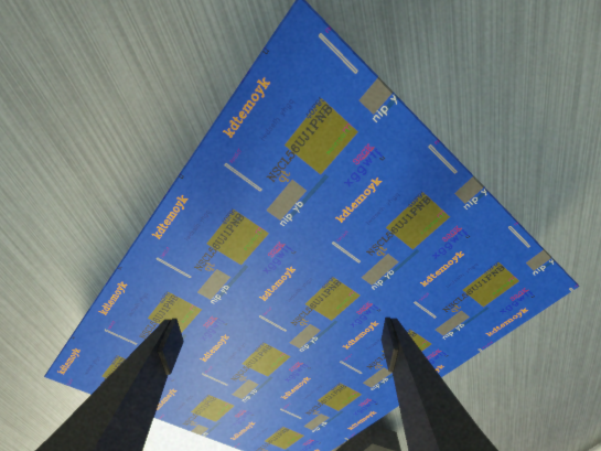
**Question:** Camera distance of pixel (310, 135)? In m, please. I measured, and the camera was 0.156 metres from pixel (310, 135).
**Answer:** 0.156

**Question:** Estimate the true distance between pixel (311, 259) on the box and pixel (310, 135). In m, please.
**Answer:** 0.071

